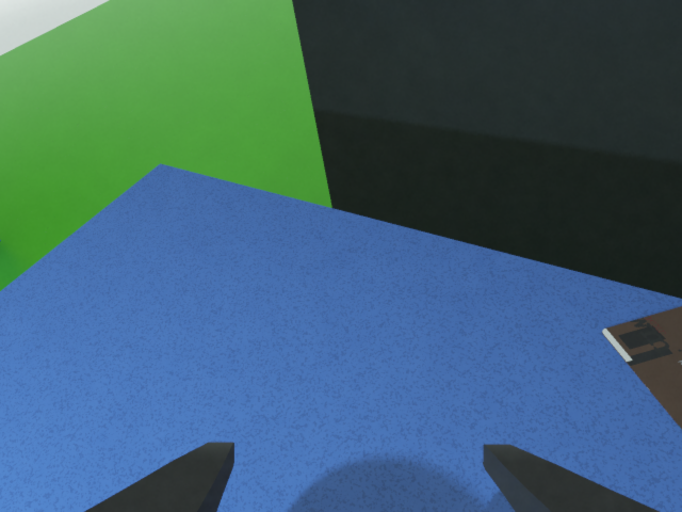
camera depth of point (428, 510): 9.8 inches
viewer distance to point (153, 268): 15.9 inches
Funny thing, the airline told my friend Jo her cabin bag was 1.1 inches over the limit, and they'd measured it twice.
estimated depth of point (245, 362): 12.8 inches
